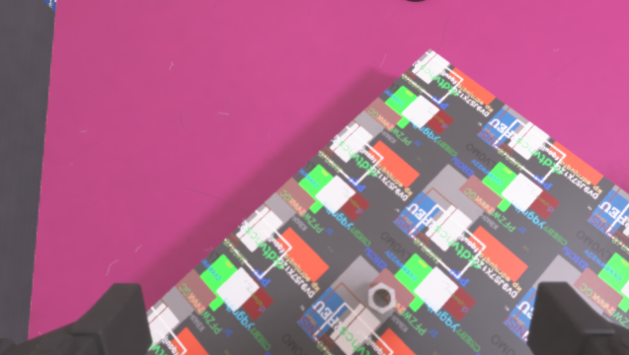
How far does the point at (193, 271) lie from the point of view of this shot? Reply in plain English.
Relative to the camera, the point at (193, 271) sits at a depth of 6 inches.

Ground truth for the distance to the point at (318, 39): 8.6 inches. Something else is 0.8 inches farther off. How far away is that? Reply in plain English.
It works out to 9.4 inches.

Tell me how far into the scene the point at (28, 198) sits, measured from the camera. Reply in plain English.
The camera is separated from the point at (28, 198) by 26.2 inches.

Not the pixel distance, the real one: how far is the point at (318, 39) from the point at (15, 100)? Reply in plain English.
In the real scene, the point at (318, 39) and the point at (15, 100) are separated by 27.5 inches, point to point.

